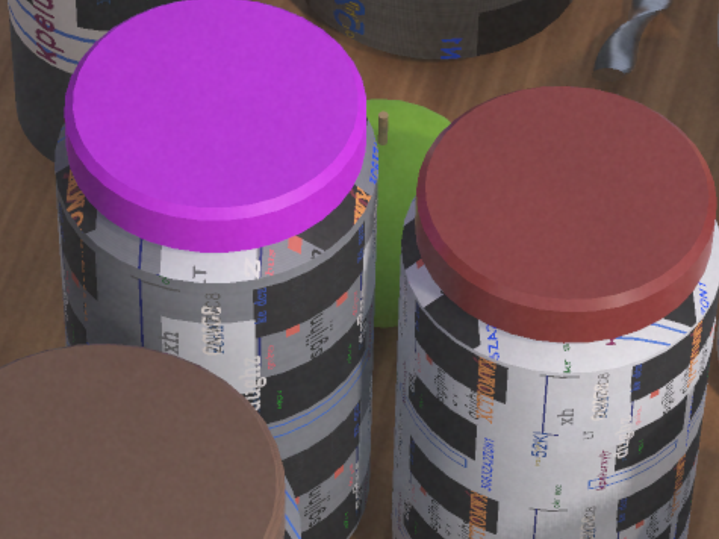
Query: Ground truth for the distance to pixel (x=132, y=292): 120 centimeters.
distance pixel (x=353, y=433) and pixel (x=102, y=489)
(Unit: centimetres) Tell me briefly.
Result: Straight line: 15.5 centimeters.
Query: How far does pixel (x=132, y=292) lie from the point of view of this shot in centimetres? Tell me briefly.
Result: The camera is 120 centimeters from pixel (x=132, y=292).
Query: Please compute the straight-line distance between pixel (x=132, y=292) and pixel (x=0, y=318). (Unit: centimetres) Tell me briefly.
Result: It comes to 20.2 centimeters.
